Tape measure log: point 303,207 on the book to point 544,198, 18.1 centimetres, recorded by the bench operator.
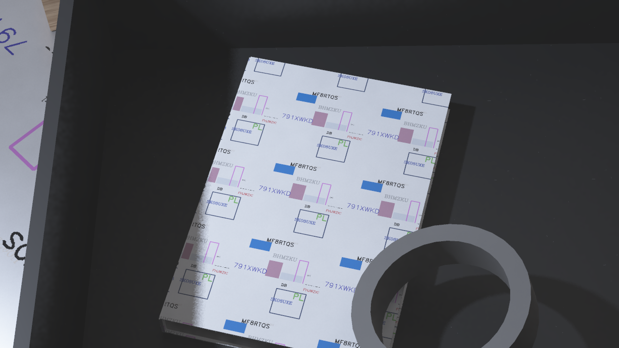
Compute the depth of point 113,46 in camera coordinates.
110.9 centimetres

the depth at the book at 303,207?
100.1 centimetres

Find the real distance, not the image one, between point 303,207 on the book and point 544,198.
18.1 centimetres

